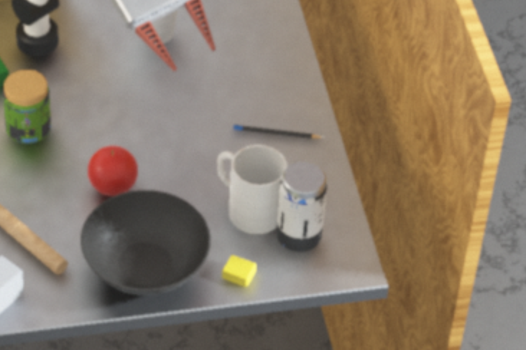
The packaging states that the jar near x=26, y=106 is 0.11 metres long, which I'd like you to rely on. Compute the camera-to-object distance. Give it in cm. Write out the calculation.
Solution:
True size = 11.0 cm (from the question)
Opposite edges: (25, 70), (29, 142)
Size in the image = sqrt((29 - 25)^2 + (142 - 70)^2) = 72 px
Focal length ≈ 1930 px
Distance from the camera = focal length * true size / size in the image = 1930 * 11.0 / 72 = 294.9 cm
